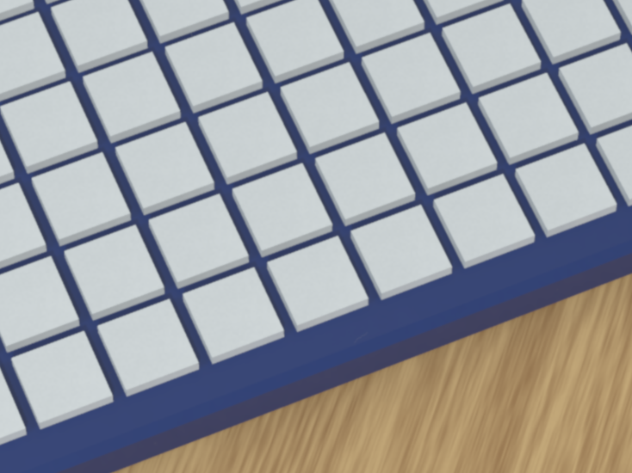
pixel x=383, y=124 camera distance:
76.2 cm
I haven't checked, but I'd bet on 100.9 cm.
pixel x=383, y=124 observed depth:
76.2 cm
